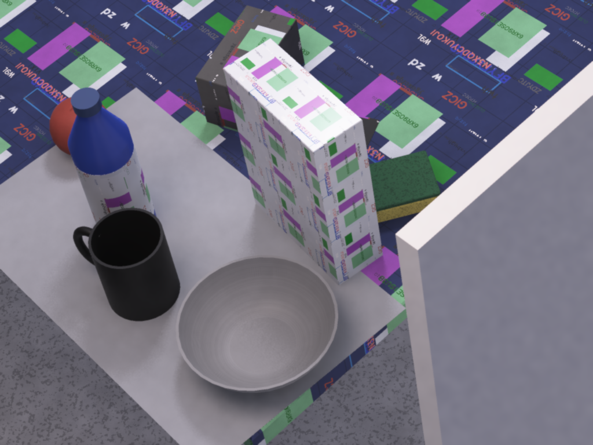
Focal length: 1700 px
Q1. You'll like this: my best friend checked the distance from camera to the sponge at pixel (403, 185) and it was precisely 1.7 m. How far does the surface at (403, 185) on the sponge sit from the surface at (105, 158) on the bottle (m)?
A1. 0.3 m

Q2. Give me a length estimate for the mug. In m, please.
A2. 0.11 m

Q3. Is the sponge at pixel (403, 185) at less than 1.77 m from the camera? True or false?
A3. true

